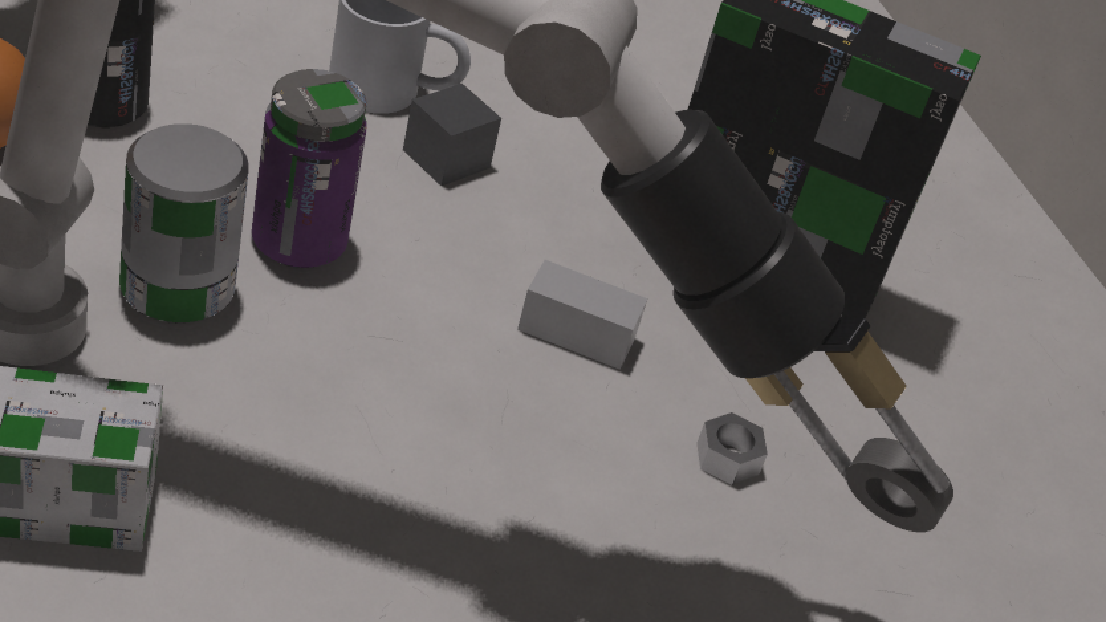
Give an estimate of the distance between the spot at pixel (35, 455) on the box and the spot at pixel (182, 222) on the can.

roughly 190 mm

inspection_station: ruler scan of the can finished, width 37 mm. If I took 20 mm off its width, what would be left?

17 mm

